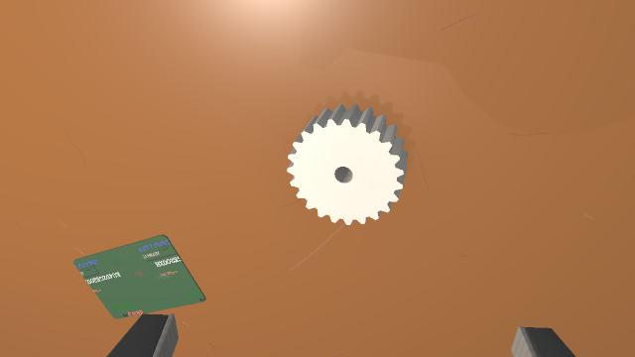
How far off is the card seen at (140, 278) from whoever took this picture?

31.8 cm

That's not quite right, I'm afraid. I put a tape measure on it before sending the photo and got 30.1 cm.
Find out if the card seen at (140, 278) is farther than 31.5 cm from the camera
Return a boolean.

false

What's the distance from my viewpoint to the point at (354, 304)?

26.6 cm

